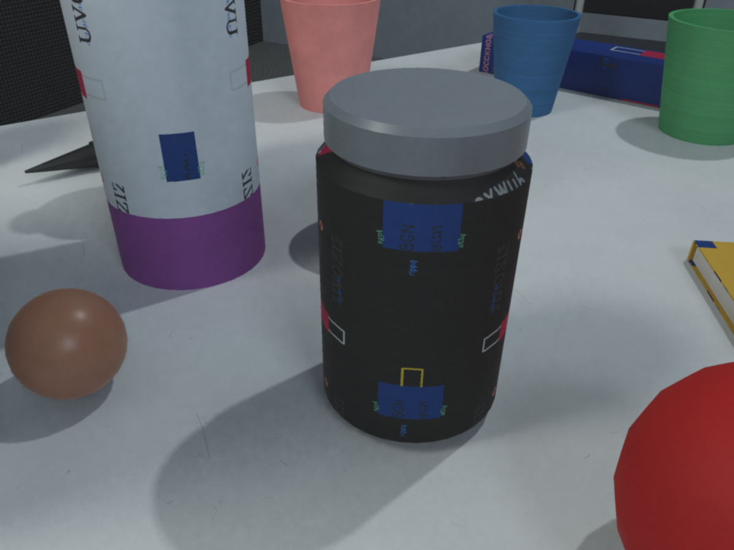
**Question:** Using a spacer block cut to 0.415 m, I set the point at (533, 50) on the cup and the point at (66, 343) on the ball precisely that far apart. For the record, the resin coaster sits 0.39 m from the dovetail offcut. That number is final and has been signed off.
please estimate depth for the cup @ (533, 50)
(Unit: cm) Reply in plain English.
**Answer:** The depth is 49.9 cm.

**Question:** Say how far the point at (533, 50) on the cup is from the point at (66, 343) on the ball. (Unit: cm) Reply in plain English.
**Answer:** Using the given value, 41.5 cm.

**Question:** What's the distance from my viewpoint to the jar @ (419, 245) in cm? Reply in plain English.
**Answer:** 18.1 cm.

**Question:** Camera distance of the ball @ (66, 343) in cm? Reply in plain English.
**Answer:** That's 22.5 cm.

